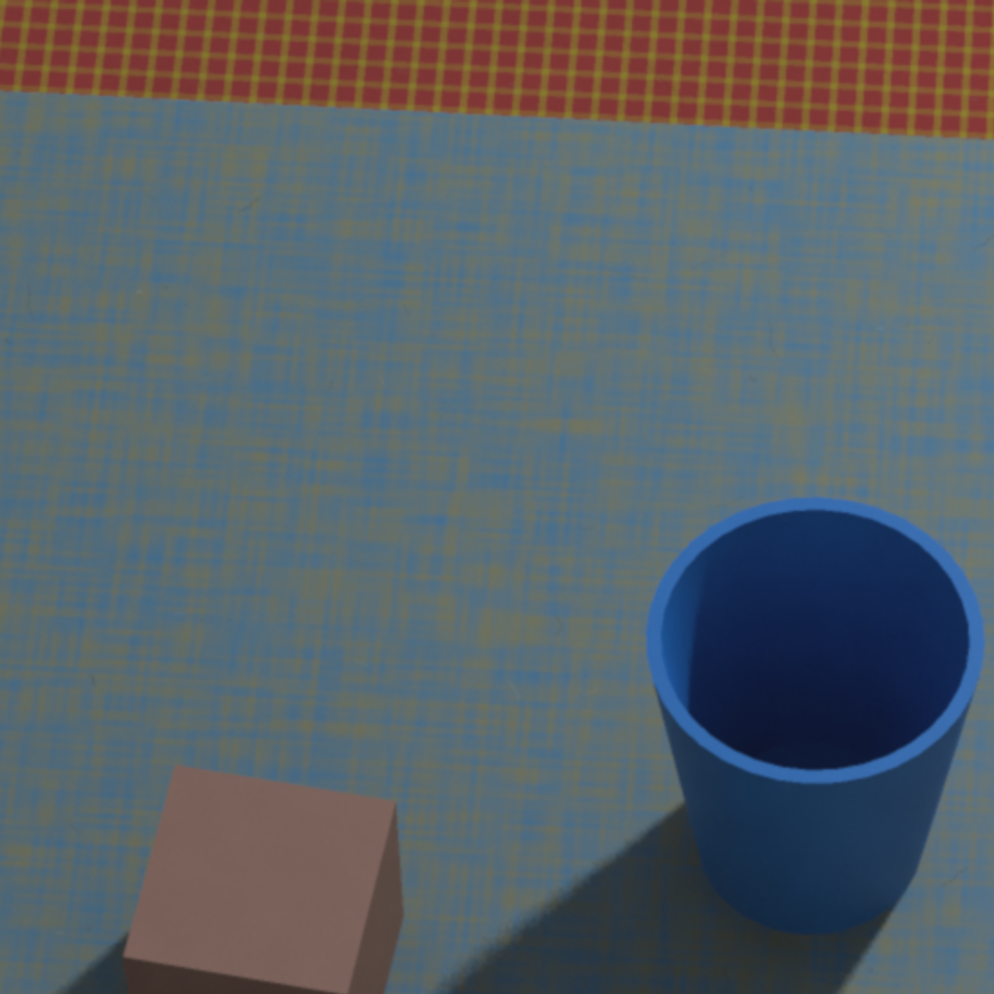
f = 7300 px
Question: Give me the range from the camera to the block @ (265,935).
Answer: Around 4.8ft.

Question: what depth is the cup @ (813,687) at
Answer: Looks like 4.9ft.

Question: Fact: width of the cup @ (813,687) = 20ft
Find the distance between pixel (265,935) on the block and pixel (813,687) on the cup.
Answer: They're about 0.4ft apart.

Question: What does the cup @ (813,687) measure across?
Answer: Roughly 0.2ft. The 20ft figure must have the wrong number or unit.

